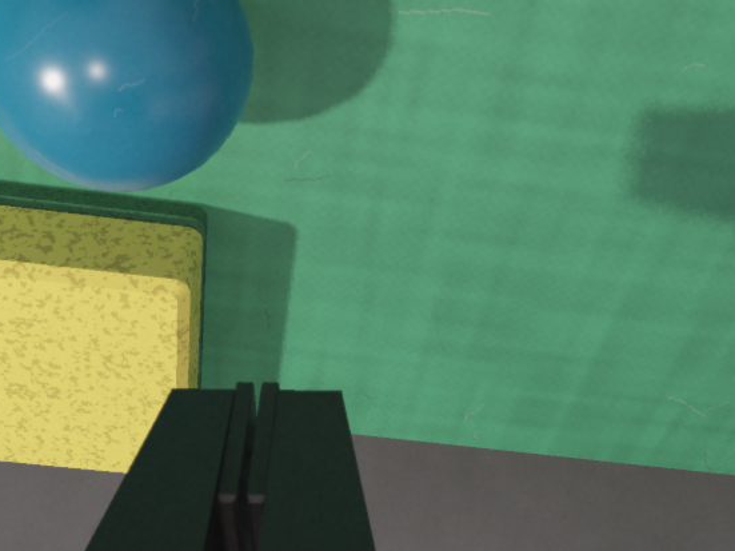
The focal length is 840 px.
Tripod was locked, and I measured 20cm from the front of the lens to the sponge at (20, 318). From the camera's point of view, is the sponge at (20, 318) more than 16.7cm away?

yes

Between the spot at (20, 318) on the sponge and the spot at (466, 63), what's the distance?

~12.2cm

